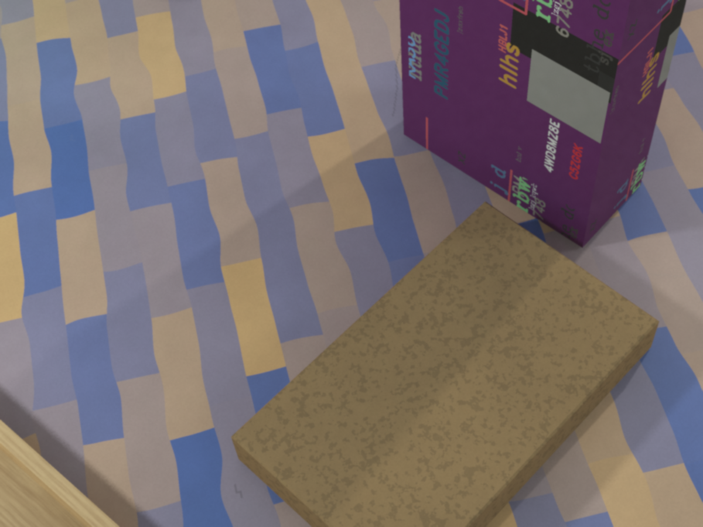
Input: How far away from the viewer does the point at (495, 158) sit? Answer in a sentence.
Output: Along the camera's viewing axis, the point at (495, 158) is 454 mm out.
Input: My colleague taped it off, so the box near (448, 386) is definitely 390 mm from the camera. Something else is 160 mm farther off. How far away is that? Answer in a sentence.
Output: It works out to 550 mm.
